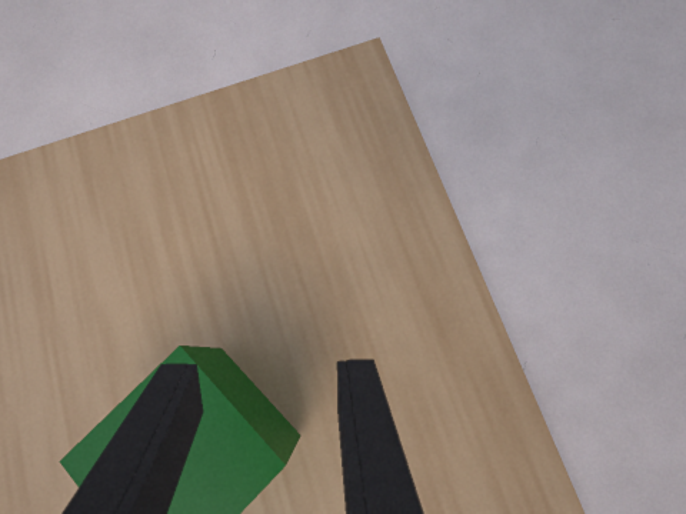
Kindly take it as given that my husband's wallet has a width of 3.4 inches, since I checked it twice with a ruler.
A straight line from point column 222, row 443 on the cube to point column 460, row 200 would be 5 inches long.
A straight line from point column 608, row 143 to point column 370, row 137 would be 3.8 inches long.
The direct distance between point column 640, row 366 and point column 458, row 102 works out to 4.9 inches.
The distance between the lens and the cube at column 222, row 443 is 4.4 inches.
